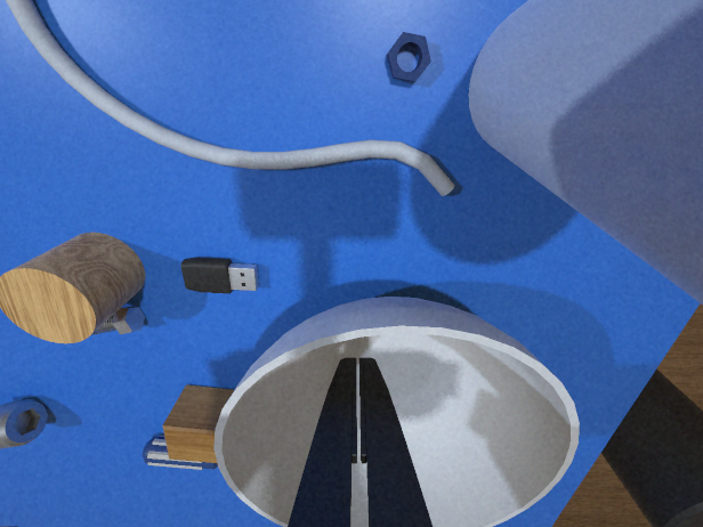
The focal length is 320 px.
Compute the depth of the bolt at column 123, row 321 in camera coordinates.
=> Roughly 6 inches from the viewpoint.
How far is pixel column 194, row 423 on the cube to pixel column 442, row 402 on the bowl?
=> Estimated: 5.3 inches.
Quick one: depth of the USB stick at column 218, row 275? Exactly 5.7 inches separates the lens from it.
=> The camera is 5.7 inches from the USB stick at column 218, row 275.
